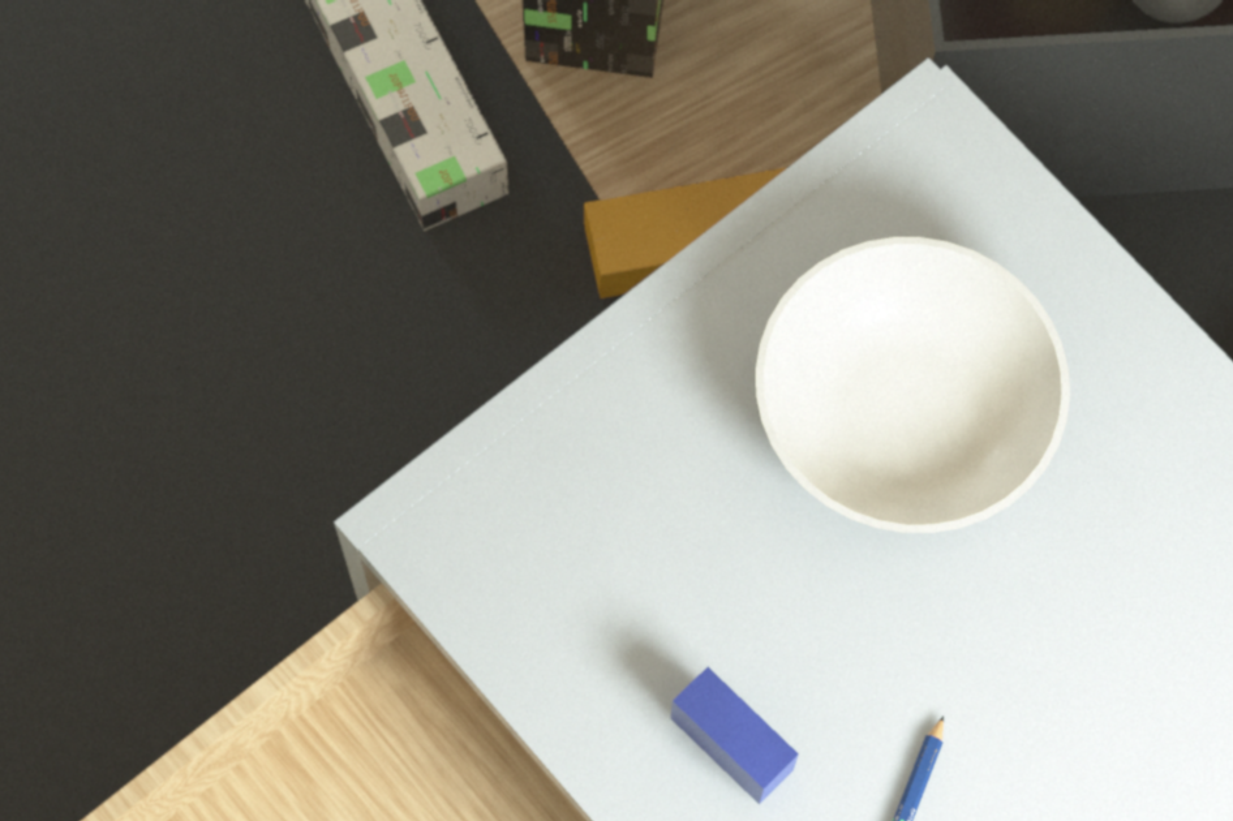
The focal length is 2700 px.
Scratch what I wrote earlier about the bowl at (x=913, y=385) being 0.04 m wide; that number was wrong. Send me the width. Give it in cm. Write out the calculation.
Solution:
Depth ≈ 102.7 cm
Endpoints: (756, 385), (1068, 385)
Apparent size = 1068 - 756 = 312 px
Actual size = depth · apparent size / focal length = 102.7 · 312 / 2700 = 11.9 cm
